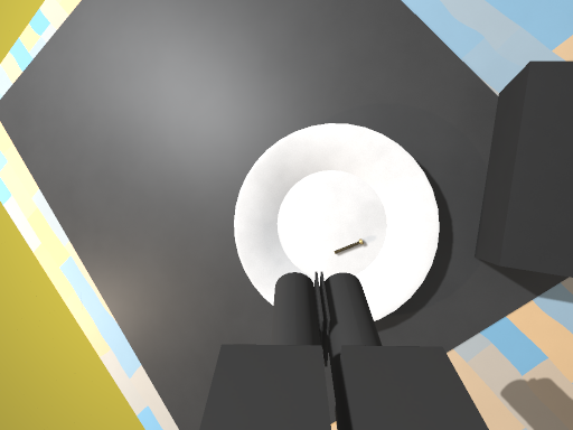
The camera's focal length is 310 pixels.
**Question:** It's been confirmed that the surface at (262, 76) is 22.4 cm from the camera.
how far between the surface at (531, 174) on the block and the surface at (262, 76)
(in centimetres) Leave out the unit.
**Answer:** 17.4

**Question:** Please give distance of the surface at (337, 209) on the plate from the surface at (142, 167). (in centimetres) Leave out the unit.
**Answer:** 16.2

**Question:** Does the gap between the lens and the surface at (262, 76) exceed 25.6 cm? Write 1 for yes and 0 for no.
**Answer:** 0

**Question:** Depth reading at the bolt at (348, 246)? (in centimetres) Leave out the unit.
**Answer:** 19.9

